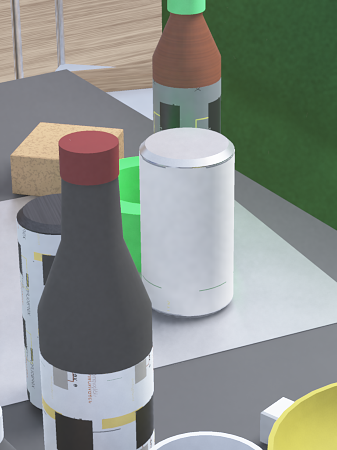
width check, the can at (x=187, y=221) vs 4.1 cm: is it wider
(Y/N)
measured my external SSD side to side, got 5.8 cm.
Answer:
Y.
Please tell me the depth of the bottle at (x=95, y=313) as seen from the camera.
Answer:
Roughly 72.6 cm.
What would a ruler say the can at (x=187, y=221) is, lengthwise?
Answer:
Around 13.4 cm, longest side.
